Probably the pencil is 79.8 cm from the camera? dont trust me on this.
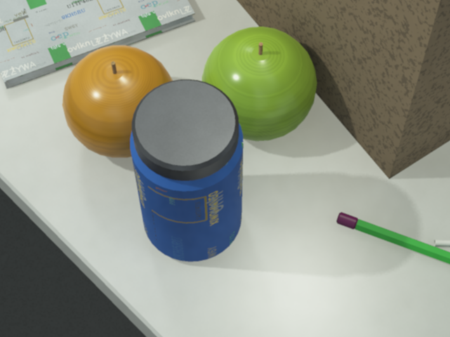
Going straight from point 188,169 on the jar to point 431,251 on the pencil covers 18.2 cm.
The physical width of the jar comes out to 5.9 cm.
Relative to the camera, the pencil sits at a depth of 61.5 cm.
